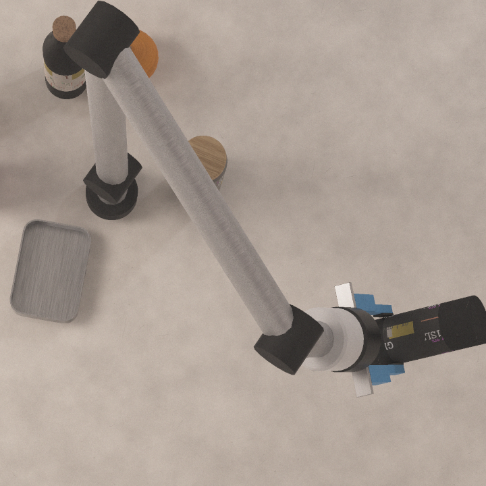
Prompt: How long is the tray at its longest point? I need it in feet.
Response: around 0.4 feet

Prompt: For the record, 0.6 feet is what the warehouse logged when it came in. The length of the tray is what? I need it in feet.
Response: That's given as 0.6 feet.

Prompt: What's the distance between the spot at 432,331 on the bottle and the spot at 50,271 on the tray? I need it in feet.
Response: I get 2.5 feet.

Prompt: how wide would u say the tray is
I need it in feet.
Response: 0.4 feet wide.

